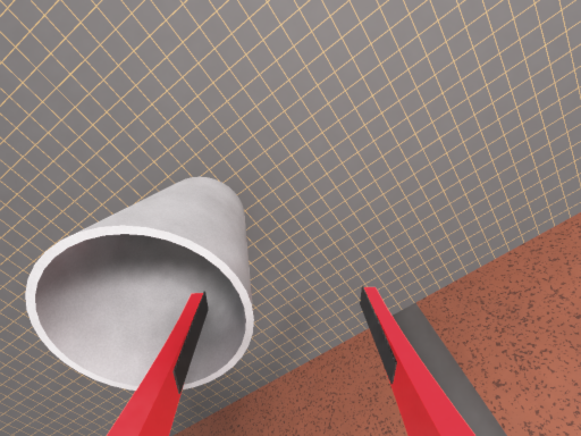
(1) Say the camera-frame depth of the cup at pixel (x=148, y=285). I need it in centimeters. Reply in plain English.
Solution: 15.7 centimeters.
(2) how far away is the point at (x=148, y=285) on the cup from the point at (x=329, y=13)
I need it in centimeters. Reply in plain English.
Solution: ~18.2 centimeters
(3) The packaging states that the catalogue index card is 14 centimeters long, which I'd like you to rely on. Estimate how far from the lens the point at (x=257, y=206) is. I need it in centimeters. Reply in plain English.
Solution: About 19.4 centimeters.
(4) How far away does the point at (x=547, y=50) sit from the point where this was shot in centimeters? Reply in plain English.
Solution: About 16.5 centimeters.
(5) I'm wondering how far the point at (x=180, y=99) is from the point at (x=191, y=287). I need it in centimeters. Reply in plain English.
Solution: About 11.3 centimeters.
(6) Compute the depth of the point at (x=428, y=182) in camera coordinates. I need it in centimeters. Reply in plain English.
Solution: Looks like 19.5 centimeters.
